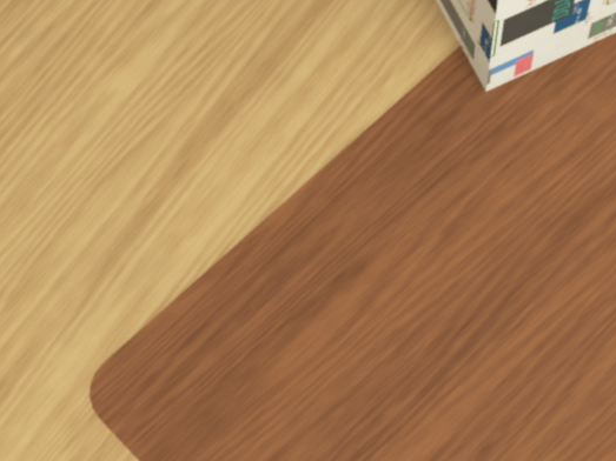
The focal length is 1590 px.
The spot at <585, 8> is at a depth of 48.5 cm.
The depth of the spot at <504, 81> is 51 cm.
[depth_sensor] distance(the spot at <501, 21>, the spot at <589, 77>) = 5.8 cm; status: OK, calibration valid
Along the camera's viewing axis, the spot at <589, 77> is 50.8 cm out.
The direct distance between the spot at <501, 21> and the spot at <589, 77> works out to 5.8 cm.
